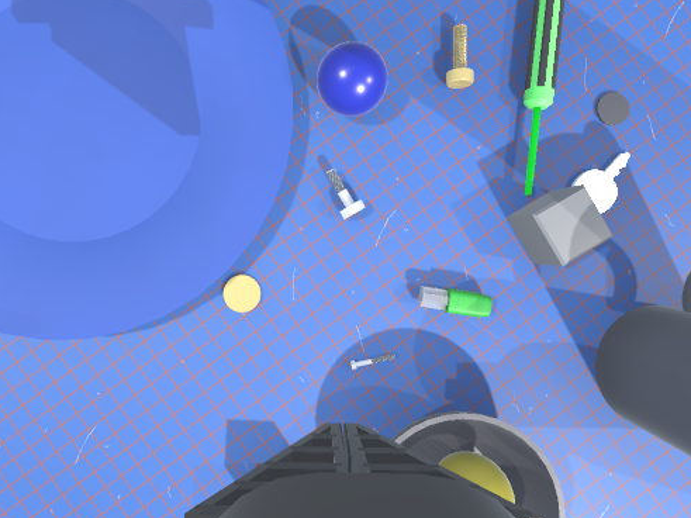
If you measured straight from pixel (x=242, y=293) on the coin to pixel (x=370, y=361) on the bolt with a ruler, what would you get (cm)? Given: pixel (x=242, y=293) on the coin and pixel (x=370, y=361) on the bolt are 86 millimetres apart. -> 8.6
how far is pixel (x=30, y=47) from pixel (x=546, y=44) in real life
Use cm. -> 30.2
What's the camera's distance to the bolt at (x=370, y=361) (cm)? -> 26.1
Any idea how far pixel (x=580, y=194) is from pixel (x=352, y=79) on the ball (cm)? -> 13.6
